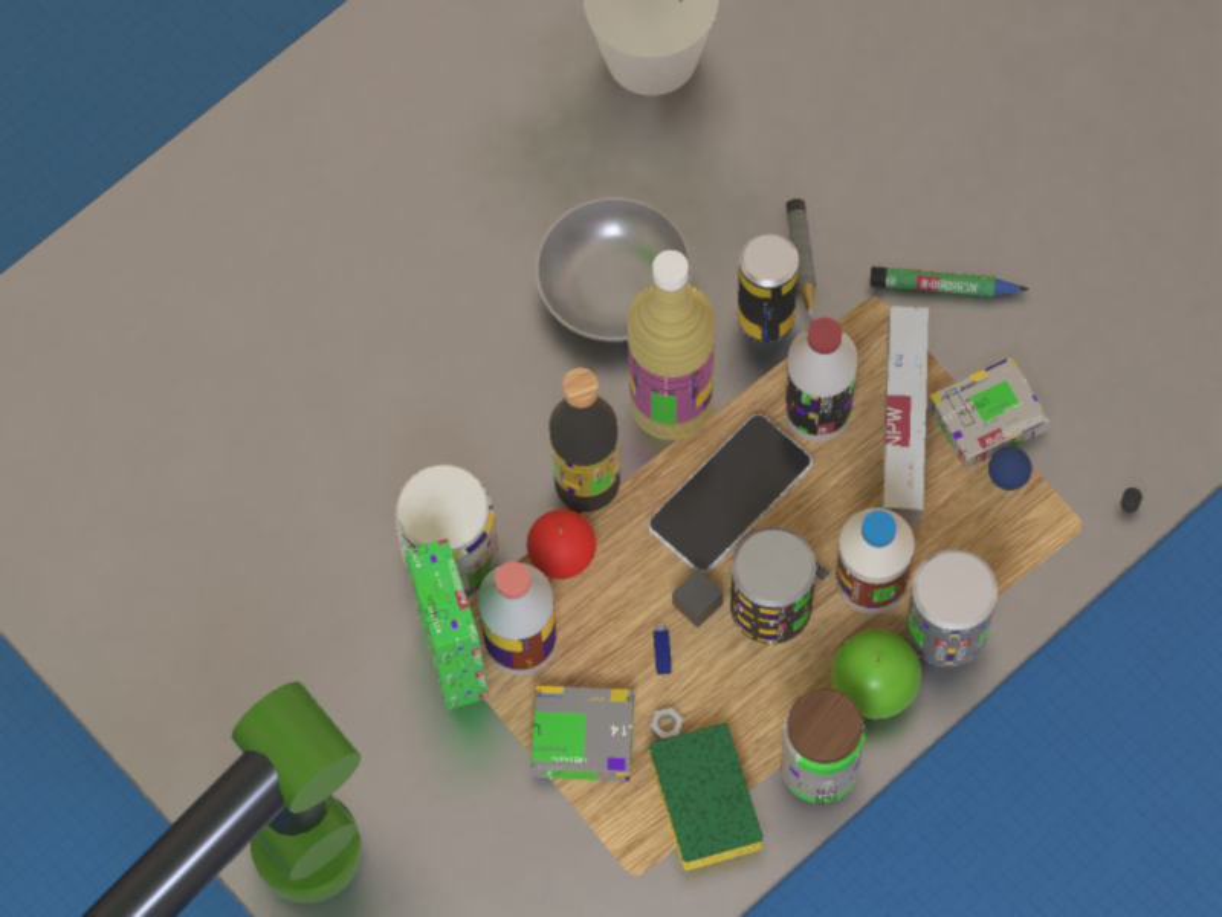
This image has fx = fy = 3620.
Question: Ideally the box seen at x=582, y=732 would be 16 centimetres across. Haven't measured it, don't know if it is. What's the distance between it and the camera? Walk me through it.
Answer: Actual size ≈ 8.6 cm
Edge pixels: (534, 731), (632, 735)
Size in the image = sqrt((632 - 534)^2 + (735 - 731)^2) = 98 px
Depth = focal length * actual size / size in the image = 3620 * 8.6 / 98 = 317.7 cm
